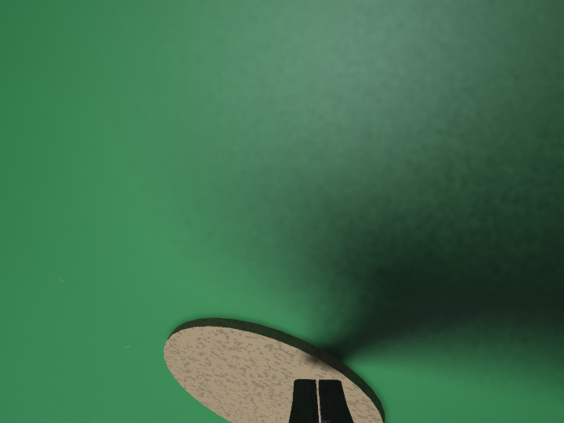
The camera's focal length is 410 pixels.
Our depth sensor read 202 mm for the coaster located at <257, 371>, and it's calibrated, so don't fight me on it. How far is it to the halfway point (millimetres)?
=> That would be 101 mm.
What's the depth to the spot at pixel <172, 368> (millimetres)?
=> It's 235 mm away.
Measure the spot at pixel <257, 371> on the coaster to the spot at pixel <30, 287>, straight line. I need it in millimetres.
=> 144 mm
